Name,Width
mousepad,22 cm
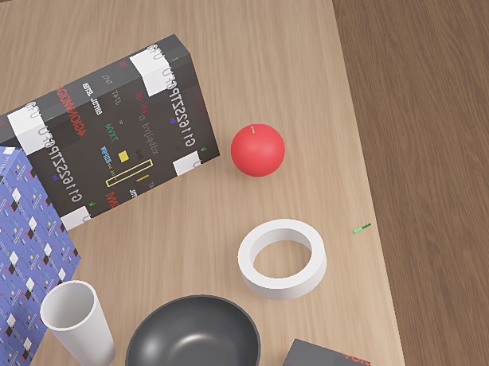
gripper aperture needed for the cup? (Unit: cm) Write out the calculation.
Distance ≈ 90.9 cm
Opposite edges: (62, 343), (101, 308)
Span in pixels = √((101 − 62)² + (343 − 308)²) = 52 px
Focal length ≈ 820 px
True span = distance × span in pixels ÷ focal length = 90.9 × 52 ÷ 820 = 5.8 cm
